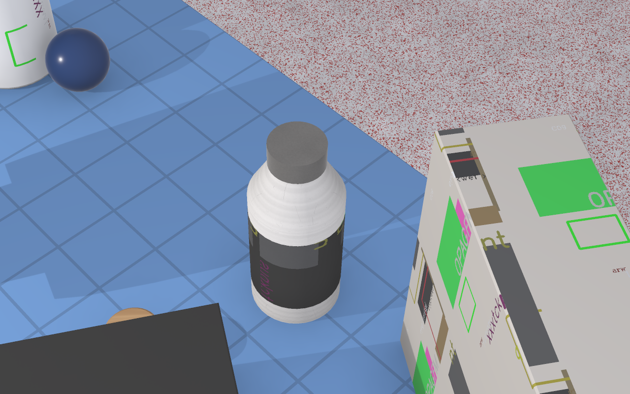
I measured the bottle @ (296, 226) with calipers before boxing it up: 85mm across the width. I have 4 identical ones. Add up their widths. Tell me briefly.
Going by the figure you gave, it's 340mm.

